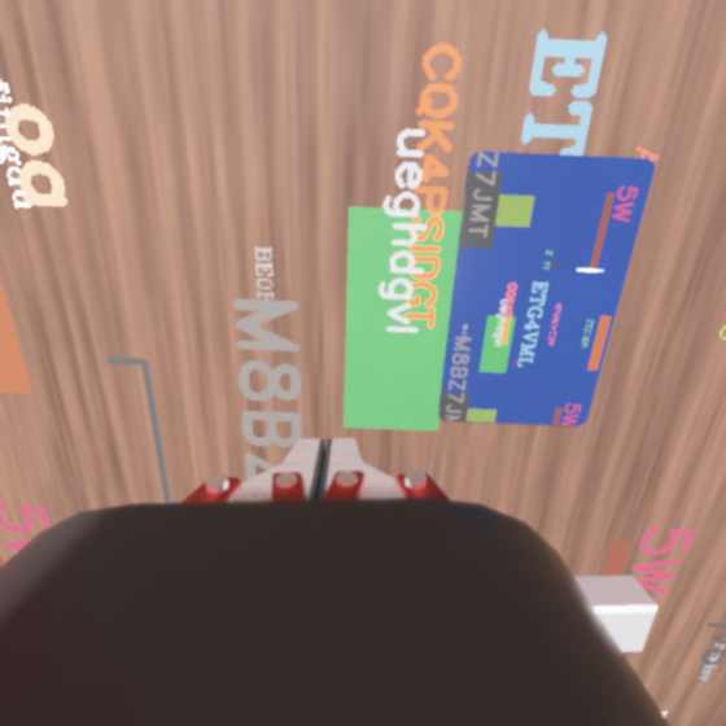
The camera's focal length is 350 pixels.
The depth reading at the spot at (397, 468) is 5.3 in.
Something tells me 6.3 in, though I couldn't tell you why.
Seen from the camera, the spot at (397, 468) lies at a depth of 5.3 in.
